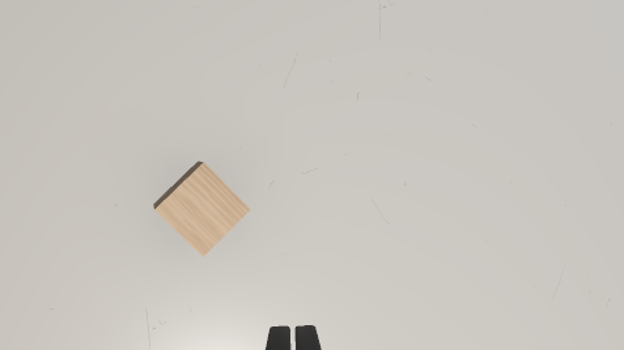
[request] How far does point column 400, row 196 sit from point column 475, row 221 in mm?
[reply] 41 mm
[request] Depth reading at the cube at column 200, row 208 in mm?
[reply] 205 mm
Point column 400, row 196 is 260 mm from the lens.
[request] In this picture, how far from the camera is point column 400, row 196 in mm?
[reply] 260 mm
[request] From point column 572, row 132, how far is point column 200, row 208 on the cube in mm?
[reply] 192 mm
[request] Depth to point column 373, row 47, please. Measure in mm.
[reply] 254 mm
